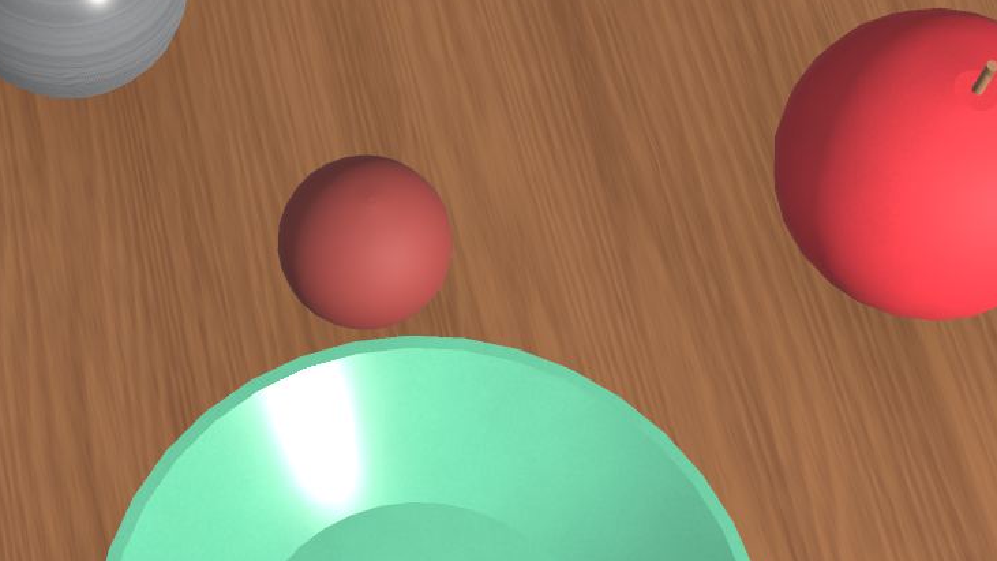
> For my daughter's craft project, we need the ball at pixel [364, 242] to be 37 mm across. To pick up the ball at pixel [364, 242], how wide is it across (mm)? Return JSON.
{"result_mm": 39}
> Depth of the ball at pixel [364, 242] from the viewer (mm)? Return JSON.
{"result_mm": 489}
